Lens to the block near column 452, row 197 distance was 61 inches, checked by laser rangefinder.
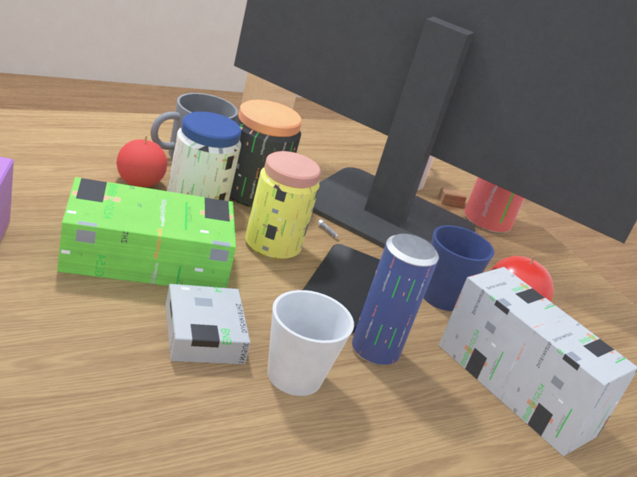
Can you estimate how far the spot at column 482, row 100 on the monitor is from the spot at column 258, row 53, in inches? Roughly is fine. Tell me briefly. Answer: It comes to 17 inches.
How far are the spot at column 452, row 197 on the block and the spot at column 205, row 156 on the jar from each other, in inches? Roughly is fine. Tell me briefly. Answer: Straight line: 22 inches.
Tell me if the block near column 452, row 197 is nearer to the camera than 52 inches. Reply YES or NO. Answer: NO
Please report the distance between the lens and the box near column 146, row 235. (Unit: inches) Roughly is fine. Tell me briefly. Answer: 41 inches from the camera.
